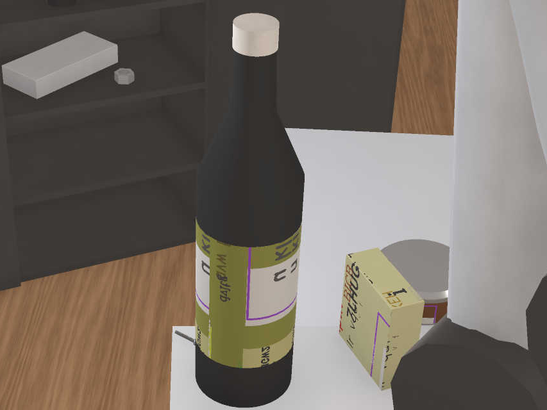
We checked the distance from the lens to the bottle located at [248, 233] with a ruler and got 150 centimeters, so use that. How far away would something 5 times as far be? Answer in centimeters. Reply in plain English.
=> That would be 750 centimeters.
